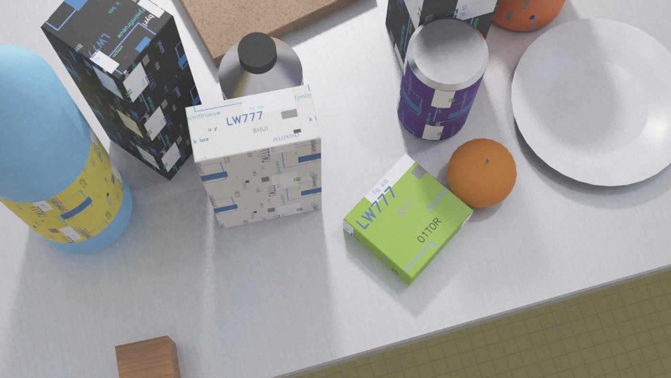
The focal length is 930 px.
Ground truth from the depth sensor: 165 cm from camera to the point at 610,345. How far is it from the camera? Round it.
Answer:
165 cm
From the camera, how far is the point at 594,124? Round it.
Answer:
85 cm
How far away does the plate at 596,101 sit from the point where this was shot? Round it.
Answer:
86 cm
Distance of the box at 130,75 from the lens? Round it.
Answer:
64 cm
